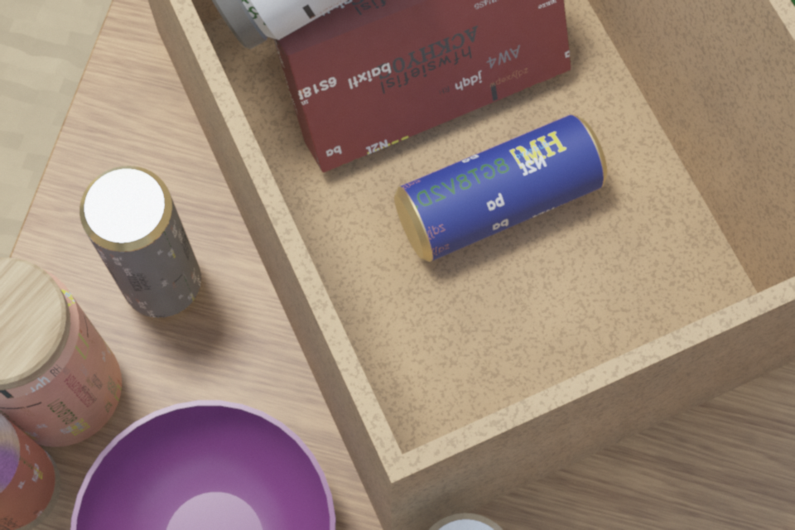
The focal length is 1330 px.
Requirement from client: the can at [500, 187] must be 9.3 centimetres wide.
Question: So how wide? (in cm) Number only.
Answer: 5.2

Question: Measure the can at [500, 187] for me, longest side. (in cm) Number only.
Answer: 13.8

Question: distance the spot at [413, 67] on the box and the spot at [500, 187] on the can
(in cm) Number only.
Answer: 9.7

